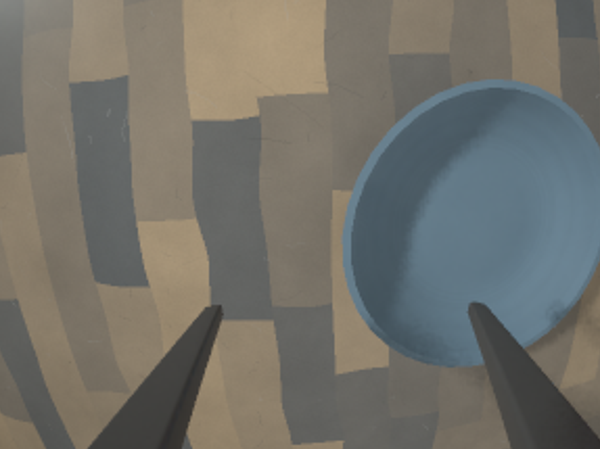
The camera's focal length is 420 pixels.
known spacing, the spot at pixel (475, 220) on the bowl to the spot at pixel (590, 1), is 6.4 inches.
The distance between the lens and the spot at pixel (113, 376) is 10.1 inches.
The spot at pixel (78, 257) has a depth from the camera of 9.1 inches.
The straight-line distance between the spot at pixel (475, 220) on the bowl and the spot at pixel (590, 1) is 6.4 inches.
